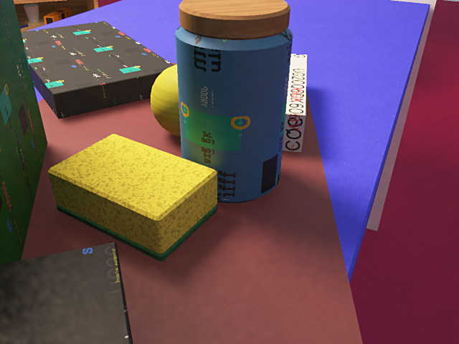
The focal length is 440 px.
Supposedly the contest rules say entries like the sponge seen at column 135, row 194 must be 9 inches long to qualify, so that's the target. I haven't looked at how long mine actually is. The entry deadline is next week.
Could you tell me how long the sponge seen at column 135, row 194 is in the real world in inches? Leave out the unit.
4
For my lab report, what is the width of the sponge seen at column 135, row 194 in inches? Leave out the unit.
3
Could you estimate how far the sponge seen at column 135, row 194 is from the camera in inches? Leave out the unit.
12
